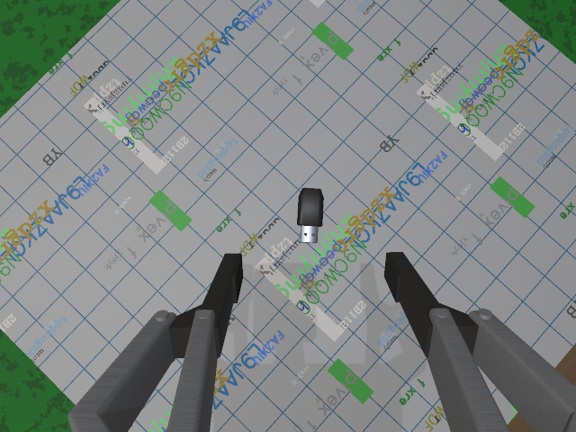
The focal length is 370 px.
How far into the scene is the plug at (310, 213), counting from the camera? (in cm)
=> Depth: 26.4 cm.
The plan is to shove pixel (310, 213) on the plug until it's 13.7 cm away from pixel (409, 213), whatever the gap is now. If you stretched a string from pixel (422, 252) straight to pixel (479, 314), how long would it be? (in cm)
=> My estimate is 14.3 cm.
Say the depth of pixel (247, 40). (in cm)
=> I'd estimate 28.5 cm.
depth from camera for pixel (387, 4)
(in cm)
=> Close to 28.7 cm.
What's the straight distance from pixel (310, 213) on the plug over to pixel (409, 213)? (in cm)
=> Roughly 7.3 cm in a straight line.
